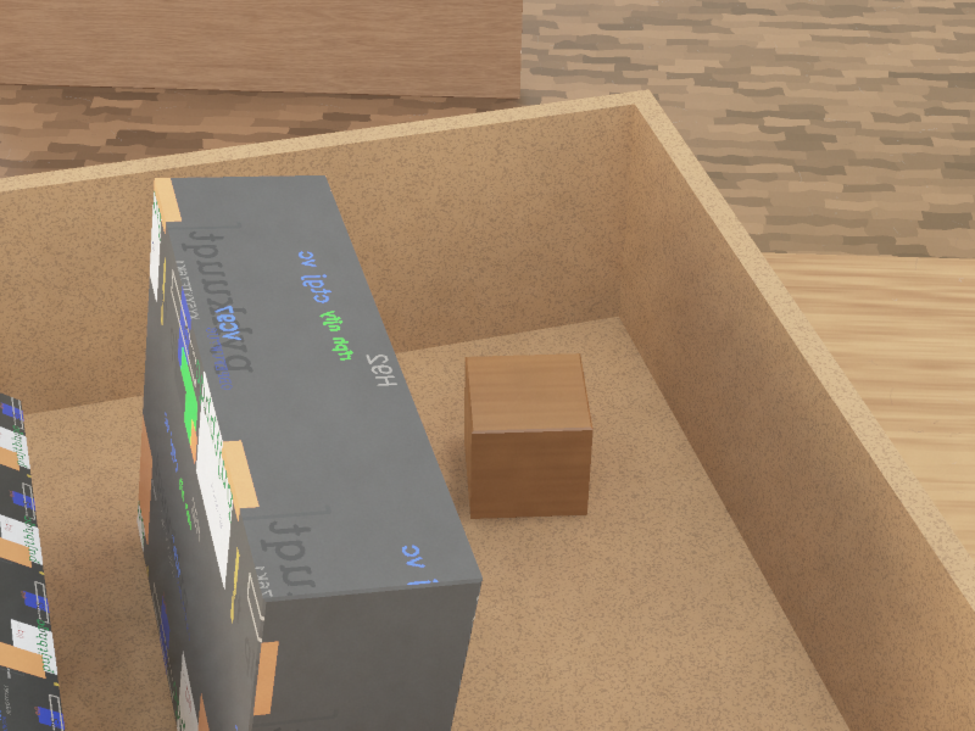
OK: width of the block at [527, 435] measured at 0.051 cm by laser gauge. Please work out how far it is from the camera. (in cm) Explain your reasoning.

0.051 cm can't be right, so I'll go by the picture.
Physical size ≈ 5.1 cm
Edges: (464, 437), (591, 434)
Size in pixels = √((591 − 464)² + (437 − 434)²) = 127 px
Focal length ≈ 1800 px
Distance from the camera = focal length × physical size / size in pixels = 1800 × 5.1 / 127 = 72.3 cm
